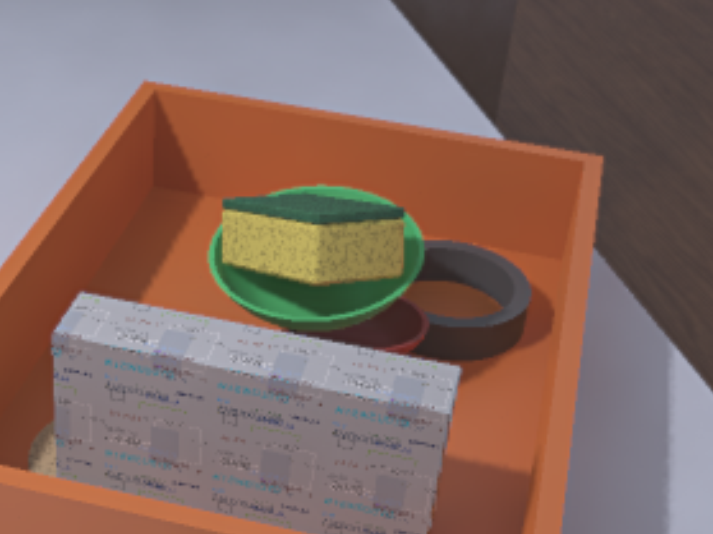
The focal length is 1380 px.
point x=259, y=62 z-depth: 1138 mm
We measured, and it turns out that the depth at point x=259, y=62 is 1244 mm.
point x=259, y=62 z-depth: 1244 mm
